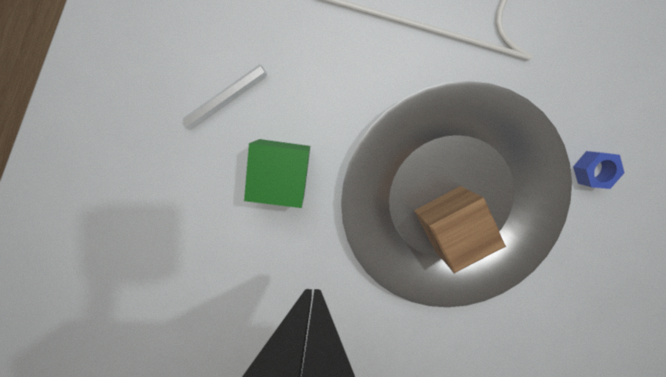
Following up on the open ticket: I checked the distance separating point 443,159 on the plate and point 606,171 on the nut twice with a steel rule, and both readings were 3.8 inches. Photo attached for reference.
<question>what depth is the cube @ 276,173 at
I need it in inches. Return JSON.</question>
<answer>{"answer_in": 6.4}</answer>
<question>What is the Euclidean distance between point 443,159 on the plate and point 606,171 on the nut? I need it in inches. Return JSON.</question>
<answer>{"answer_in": 3.8}</answer>
